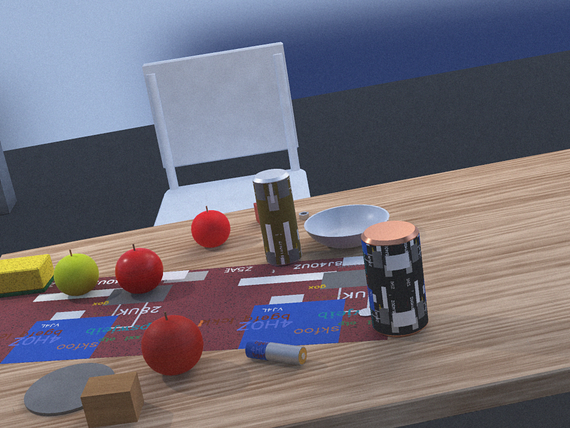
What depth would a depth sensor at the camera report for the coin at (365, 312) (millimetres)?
approximately 1020 mm

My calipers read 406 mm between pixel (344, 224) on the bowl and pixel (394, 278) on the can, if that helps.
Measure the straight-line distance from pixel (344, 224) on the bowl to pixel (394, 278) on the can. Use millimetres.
406 mm

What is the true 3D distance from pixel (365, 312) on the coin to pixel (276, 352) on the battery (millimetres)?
approximately 157 mm

